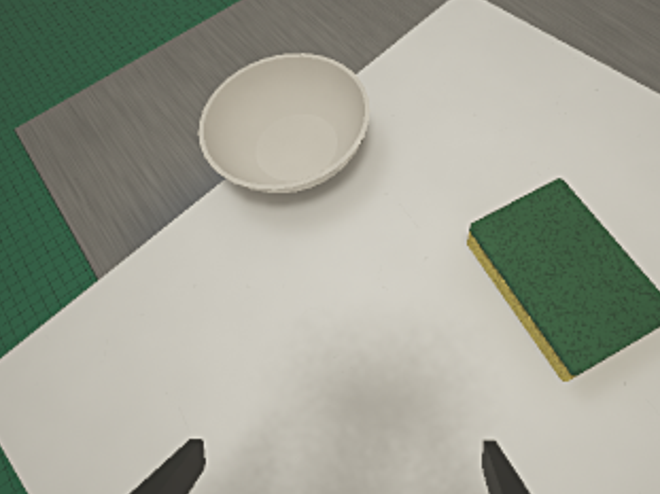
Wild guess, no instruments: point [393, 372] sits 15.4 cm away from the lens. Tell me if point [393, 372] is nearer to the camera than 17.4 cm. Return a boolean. false
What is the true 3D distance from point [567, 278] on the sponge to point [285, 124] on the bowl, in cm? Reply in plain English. From point [567, 278] on the sponge to point [285, 124] on the bowl it is 22 cm.
